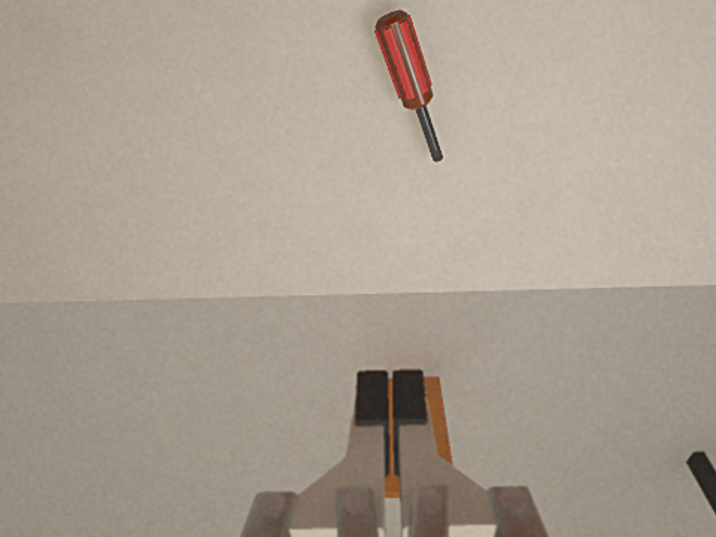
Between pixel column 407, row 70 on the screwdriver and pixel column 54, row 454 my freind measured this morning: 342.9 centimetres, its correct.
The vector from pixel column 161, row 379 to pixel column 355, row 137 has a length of 244.1 centimetres.
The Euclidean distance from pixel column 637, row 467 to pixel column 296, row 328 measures 254 centimetres.
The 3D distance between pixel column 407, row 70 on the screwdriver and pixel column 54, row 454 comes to 342.9 centimetres.
